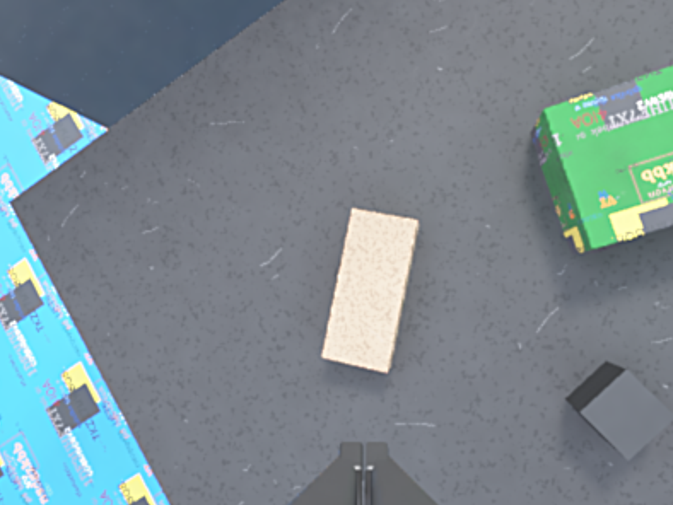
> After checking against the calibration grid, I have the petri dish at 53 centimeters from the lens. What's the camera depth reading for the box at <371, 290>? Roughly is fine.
Depth: 38 centimeters.
